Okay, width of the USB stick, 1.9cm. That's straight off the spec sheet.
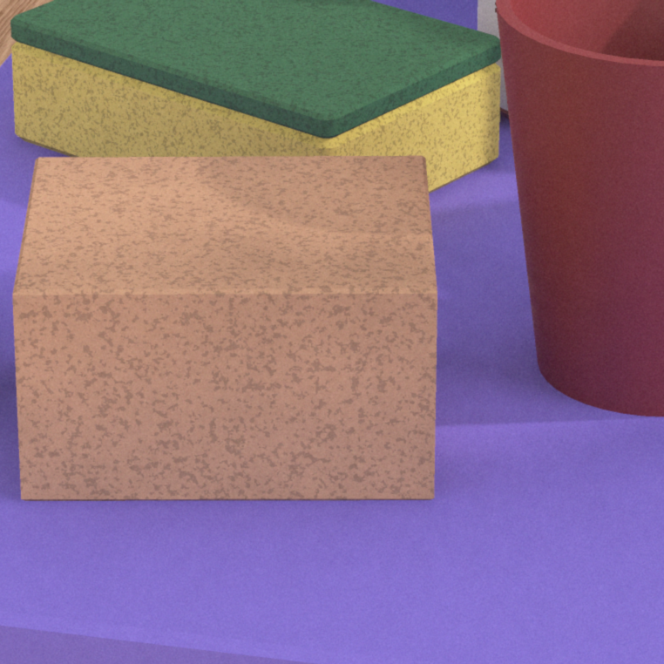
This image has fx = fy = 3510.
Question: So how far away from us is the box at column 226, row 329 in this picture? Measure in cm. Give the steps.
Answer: True size ≈ 8.3 cm
Edge pixels: (14, 329), (436, 327)
Size in pixels = √((436 - 14)² + (329 - 327)²) = 422 px
Depth = focal length × true size / size in pixels = 3510 × 8.3 / 422 = 69.0 cm
